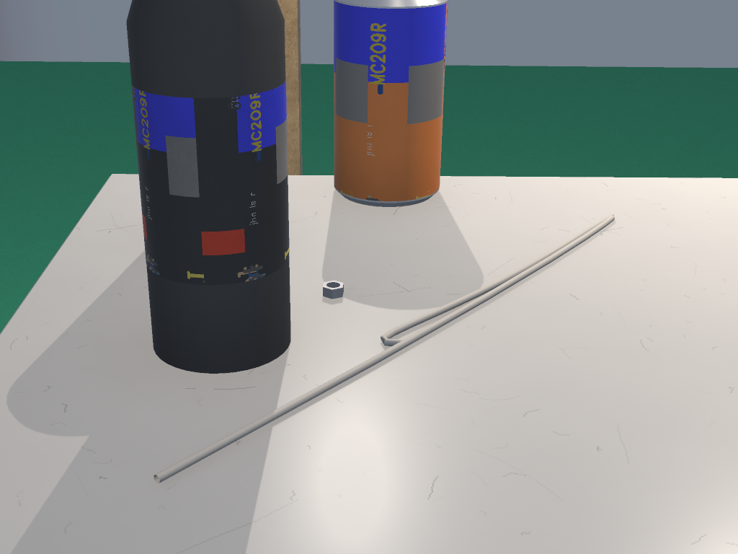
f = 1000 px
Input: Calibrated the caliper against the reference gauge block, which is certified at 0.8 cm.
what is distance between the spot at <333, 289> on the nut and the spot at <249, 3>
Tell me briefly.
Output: Just about 15.8 cm.
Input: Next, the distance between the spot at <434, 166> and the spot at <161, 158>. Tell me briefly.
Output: roughly 25.4 cm
